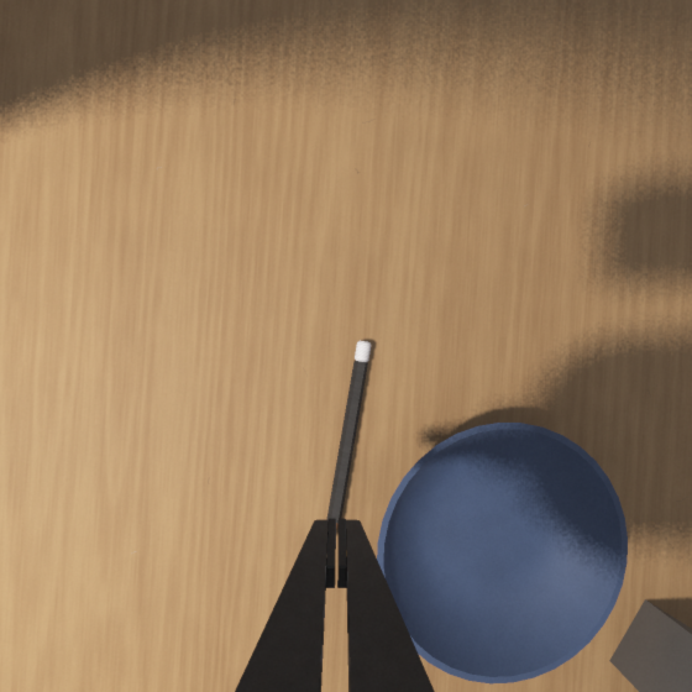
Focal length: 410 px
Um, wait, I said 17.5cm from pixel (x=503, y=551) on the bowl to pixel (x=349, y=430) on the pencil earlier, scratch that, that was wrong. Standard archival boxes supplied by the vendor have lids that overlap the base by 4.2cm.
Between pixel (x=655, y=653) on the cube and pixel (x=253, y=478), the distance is 21.4cm.
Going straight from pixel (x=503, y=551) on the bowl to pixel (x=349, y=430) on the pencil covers 10.1cm.
